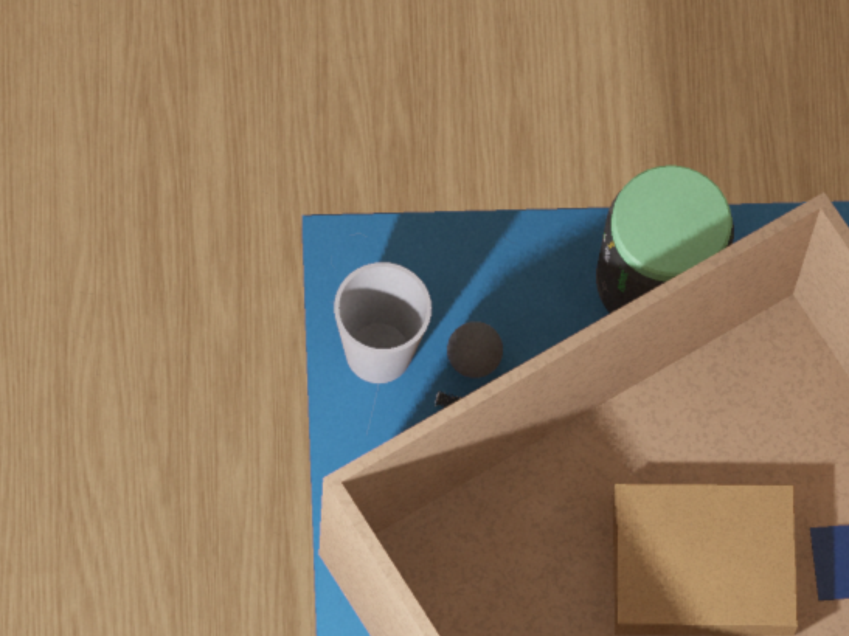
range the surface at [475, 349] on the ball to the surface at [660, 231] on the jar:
0.5 ft
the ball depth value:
11 ft
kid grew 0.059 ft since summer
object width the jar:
0.3 ft
